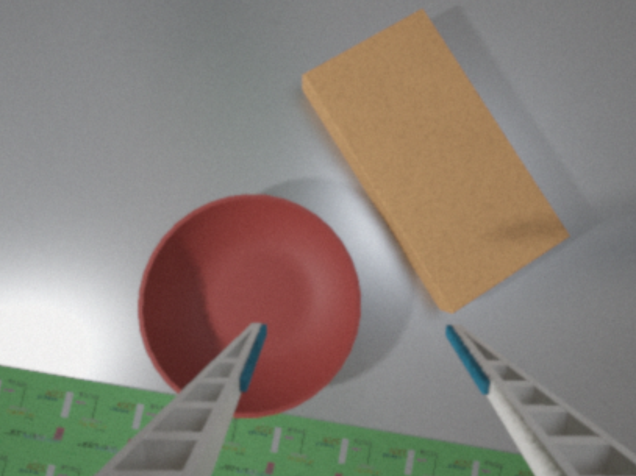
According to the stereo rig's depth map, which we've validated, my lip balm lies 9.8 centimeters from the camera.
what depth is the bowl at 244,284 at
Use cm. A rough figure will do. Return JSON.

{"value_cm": 25}

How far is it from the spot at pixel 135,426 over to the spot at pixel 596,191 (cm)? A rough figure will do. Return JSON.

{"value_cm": 121}

